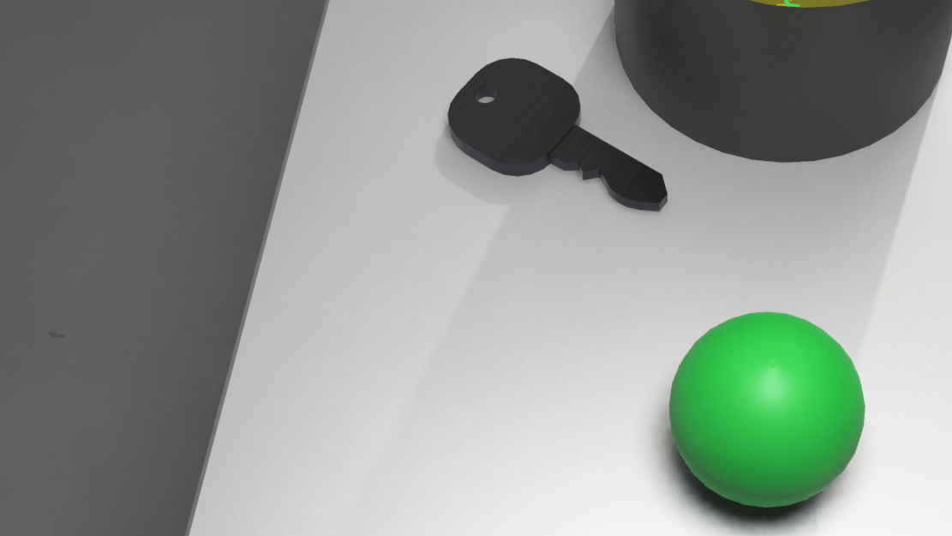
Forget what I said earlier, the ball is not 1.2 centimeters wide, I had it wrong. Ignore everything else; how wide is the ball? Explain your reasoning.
Depth: about 22.8 cm
Edge pixels: (697, 340), (835, 478)
Apparent size = sqrt((835 - 697)^2 + (478 - 340)^2) = 195 px
Focal length: about 1590 px
Real size = depth * apparent size / focal length = 22.8 * 195 / 1590 = 2.8 cm
